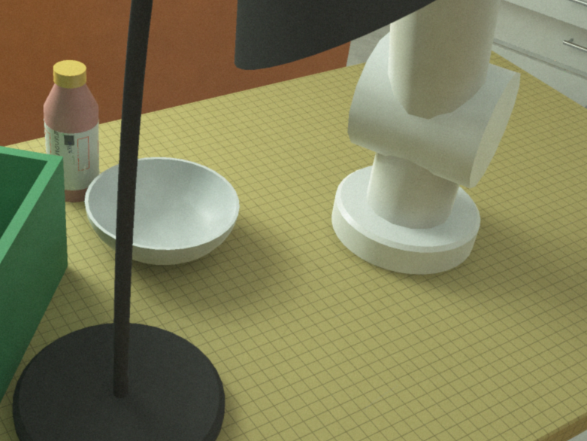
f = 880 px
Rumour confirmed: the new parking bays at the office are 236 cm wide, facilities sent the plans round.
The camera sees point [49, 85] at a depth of 123 cm.
